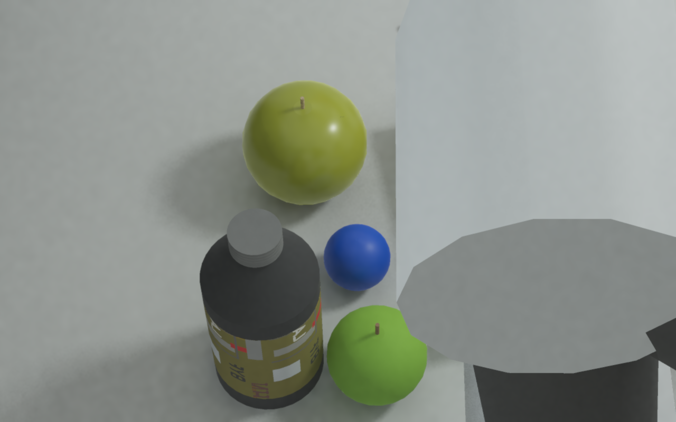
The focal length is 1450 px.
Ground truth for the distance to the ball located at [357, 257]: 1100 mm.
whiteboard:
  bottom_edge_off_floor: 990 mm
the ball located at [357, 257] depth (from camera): 1100 mm
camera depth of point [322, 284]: 1143 mm
